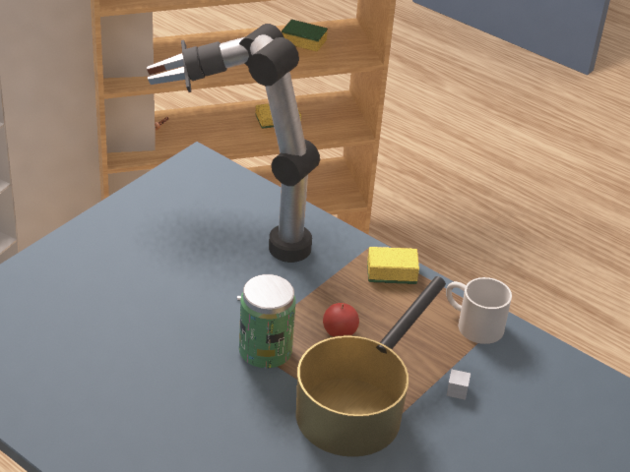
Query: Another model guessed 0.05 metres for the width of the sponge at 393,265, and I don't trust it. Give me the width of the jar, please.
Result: 0.08 metres
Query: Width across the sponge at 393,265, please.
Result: 0.06 metres
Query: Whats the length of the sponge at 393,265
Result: 0.09 metres
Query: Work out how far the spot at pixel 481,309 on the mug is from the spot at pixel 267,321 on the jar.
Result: 0.37 metres
